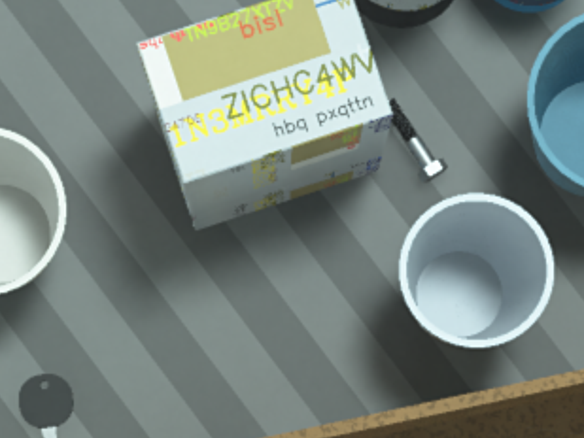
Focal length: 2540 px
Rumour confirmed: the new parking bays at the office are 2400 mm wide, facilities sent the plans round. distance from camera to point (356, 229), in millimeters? ~1208 mm
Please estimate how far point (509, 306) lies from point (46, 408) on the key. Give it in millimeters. ~223 mm
